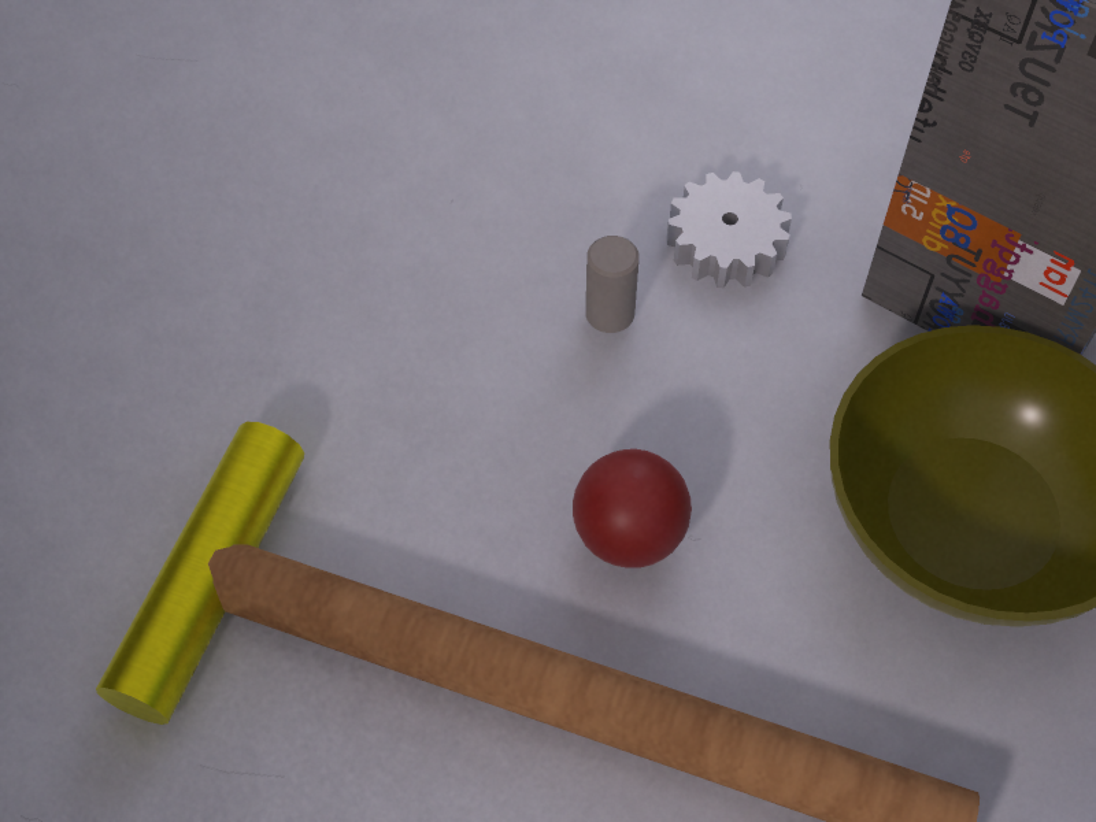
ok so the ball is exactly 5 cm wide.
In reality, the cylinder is 2 cm wide.
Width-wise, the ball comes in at 5 cm.
